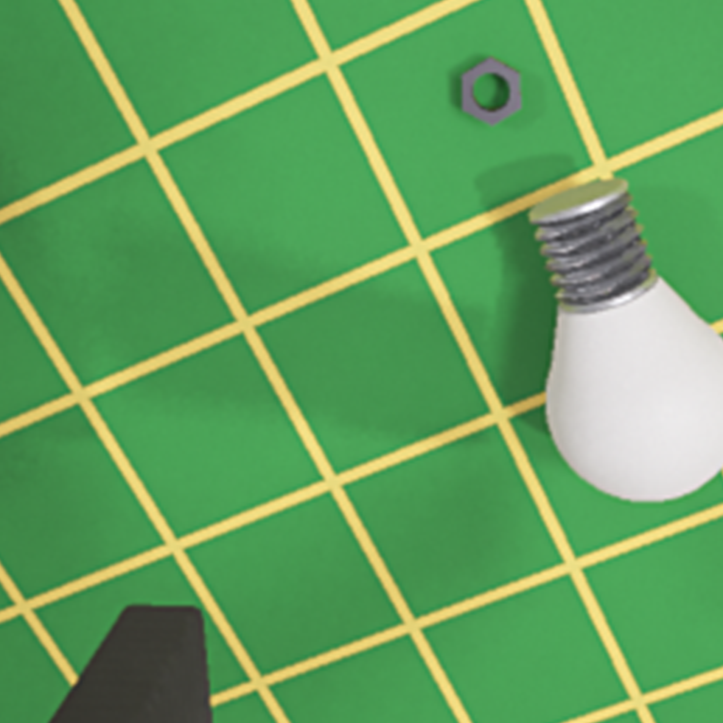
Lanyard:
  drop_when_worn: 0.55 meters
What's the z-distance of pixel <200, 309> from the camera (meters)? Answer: 0.185 meters
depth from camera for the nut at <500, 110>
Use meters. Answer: 0.159 meters
